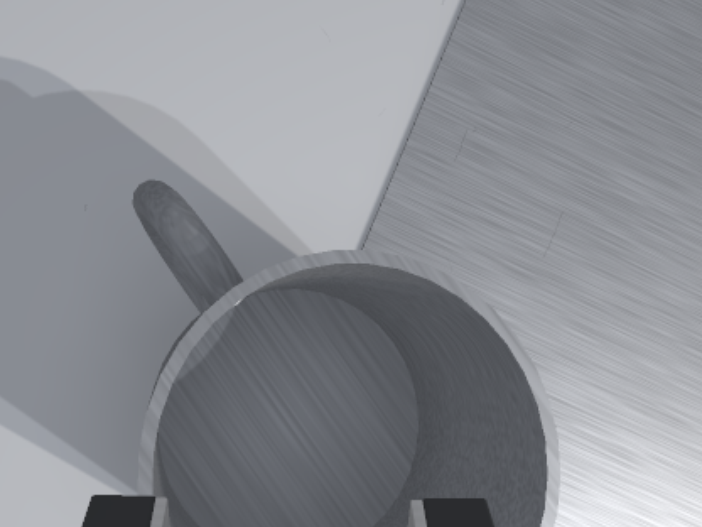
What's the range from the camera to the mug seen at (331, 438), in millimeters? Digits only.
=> 266
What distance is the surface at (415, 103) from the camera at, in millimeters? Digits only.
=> 289
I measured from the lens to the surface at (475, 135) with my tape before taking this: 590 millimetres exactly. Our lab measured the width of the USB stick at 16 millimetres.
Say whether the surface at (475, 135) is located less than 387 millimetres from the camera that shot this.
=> No
